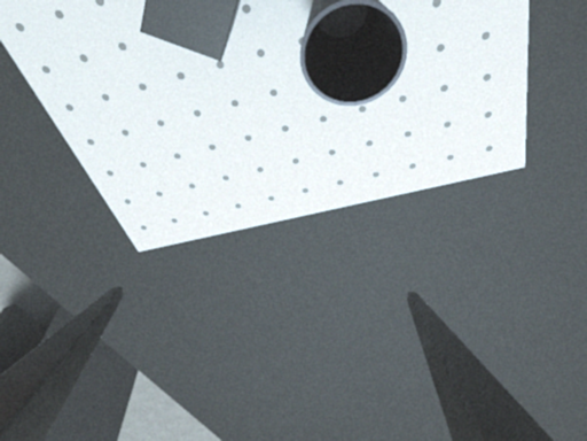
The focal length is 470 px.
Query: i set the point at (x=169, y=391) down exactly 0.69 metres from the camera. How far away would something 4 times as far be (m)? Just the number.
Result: 2.76
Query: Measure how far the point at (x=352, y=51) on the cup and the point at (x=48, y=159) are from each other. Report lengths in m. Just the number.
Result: 0.298
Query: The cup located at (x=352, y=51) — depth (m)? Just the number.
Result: 0.352
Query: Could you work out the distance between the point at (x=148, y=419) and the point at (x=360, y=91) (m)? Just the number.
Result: 2.426
